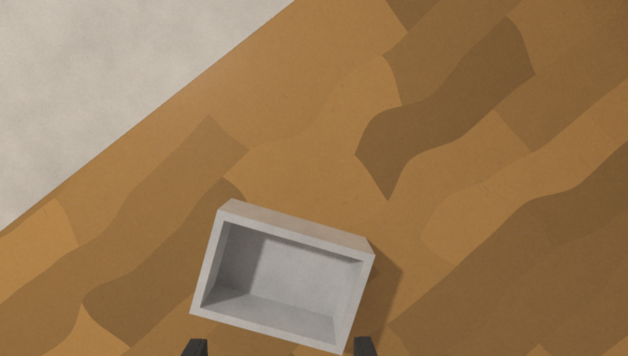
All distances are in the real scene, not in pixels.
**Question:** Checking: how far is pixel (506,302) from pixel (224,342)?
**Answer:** 19.8 cm

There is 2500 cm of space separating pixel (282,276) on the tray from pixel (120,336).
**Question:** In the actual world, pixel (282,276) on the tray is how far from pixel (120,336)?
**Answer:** That 2500 cm doesn't fit this picture. I'd estimate 12.1 cm.

